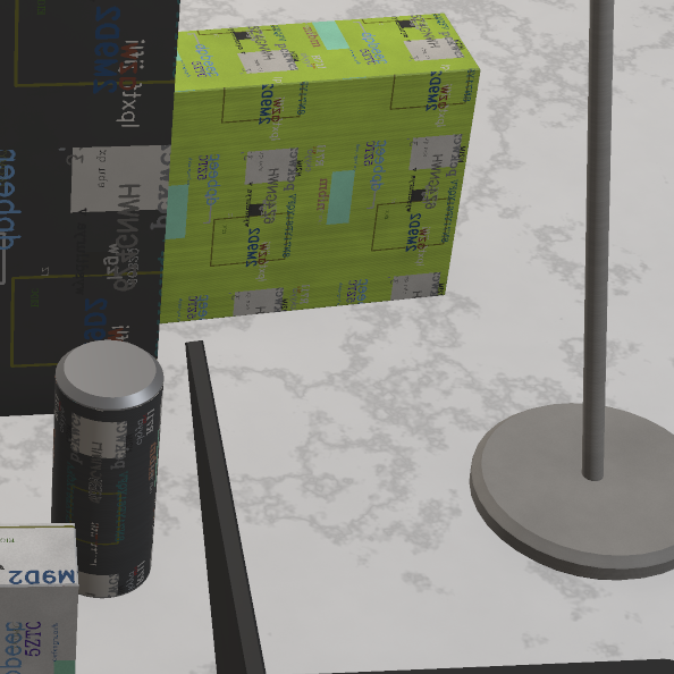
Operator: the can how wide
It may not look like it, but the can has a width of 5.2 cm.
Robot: 5.2 cm
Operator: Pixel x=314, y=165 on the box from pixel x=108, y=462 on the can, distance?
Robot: 28.3 cm
